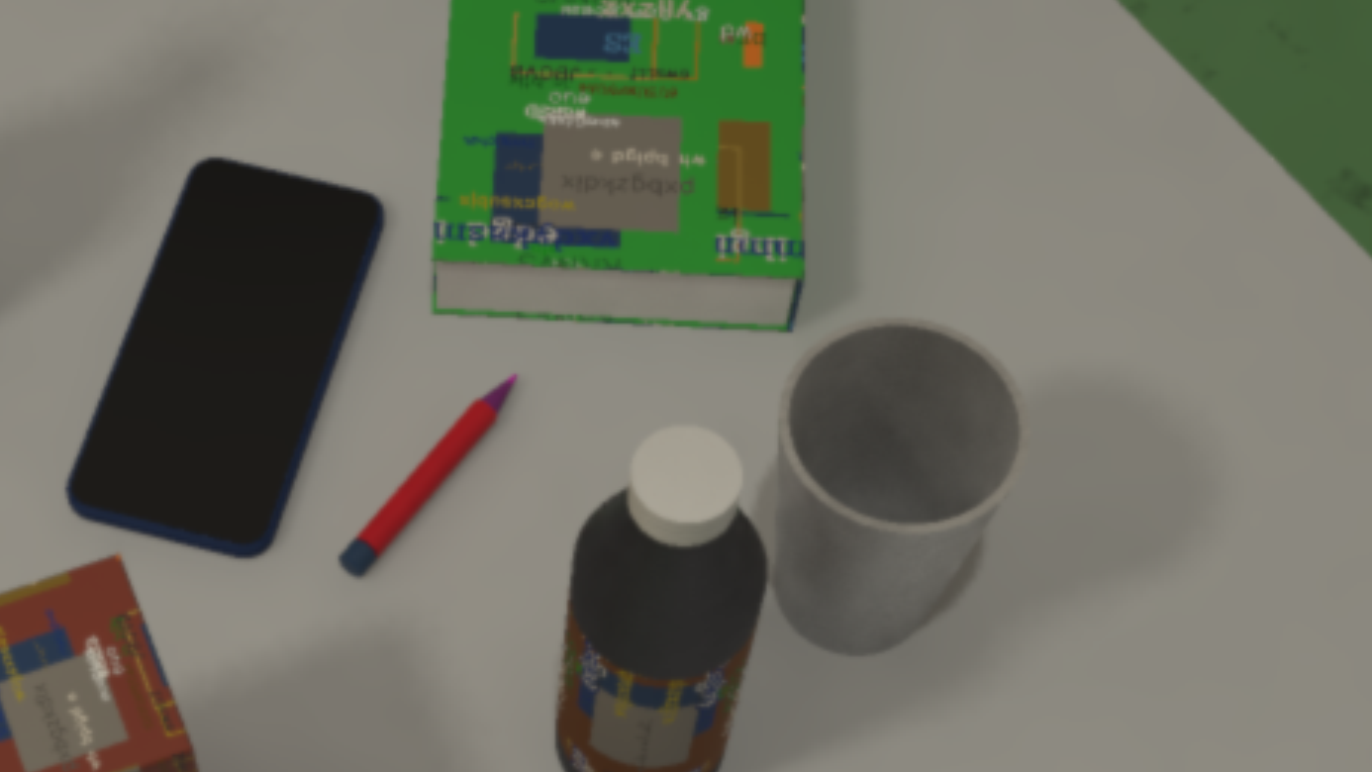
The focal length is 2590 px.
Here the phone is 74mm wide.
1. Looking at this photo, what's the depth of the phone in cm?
Around 91.2 centimeters.
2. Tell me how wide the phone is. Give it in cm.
7.4 centimeters.
